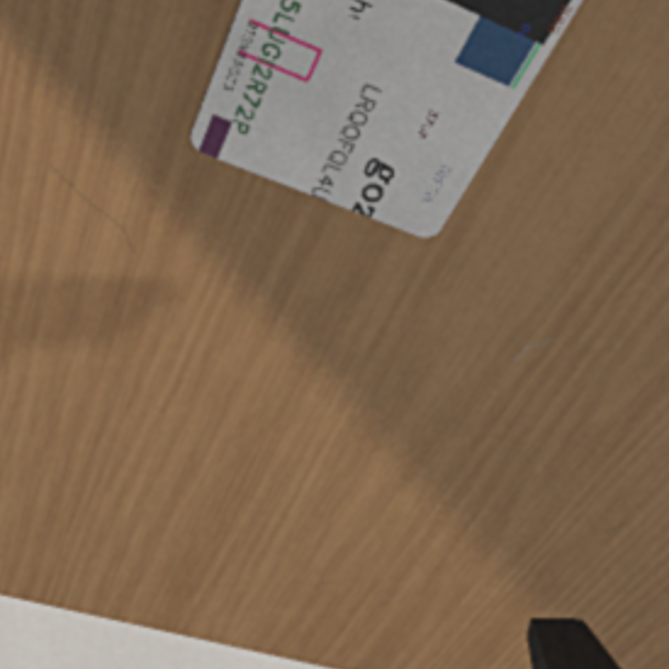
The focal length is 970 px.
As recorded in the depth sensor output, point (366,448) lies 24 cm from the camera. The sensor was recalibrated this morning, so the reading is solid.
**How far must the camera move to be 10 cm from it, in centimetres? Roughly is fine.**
Going by the figure you gave, it's 14 cm.

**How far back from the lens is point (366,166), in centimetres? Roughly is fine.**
The depth is 19 cm.

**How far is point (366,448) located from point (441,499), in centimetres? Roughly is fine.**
3 cm

